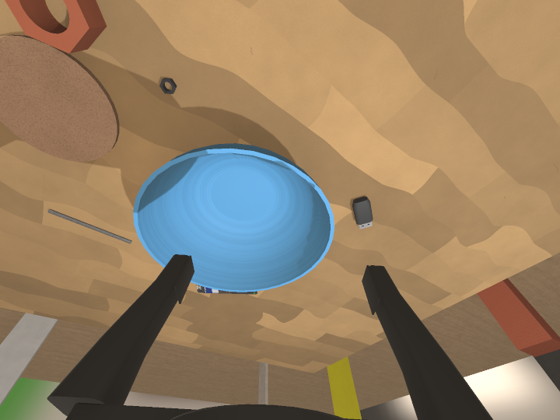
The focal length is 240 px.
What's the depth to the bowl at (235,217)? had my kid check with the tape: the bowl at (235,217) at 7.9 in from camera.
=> 7.9 in
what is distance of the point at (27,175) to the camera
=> 6.8 in
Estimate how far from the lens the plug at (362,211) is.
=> 7.7 in
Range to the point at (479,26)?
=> 5 in
